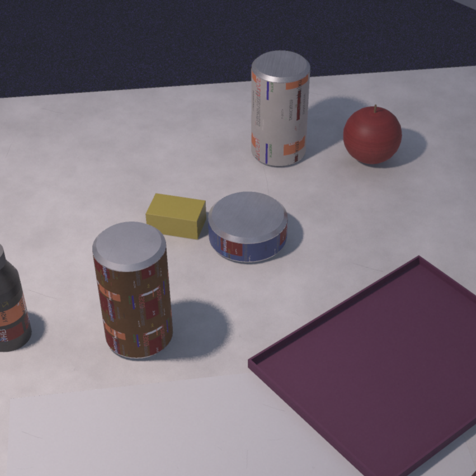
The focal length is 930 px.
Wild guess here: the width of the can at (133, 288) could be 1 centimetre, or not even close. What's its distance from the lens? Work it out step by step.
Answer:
Real span: about 6.4 cm
Edges: (98, 292), (169, 287)
Span in the image = sqrt((169 - 98)^2 + (292 - 287)^2) = 71 px
Depth = focal length * real span / span in the image = 930 * 6.4 / 71 = 83.8 cm
